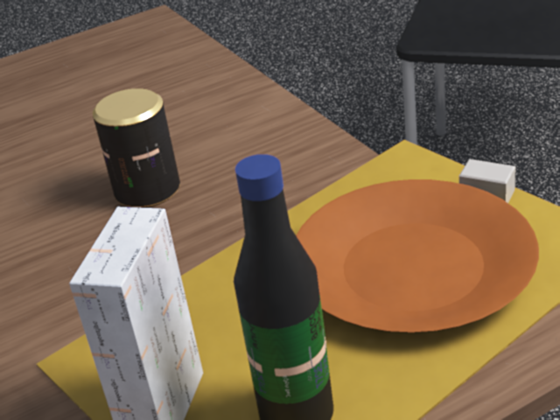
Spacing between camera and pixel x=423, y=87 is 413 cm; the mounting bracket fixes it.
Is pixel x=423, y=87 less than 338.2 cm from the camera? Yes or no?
No
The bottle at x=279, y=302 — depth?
89.1 cm from the camera.
